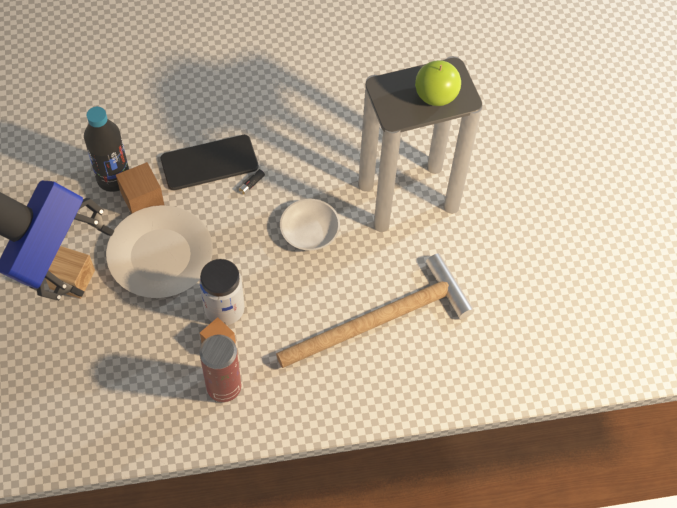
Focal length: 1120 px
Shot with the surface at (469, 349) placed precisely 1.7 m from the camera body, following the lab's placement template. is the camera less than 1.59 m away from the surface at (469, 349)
no
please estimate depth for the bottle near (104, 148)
1.72 m
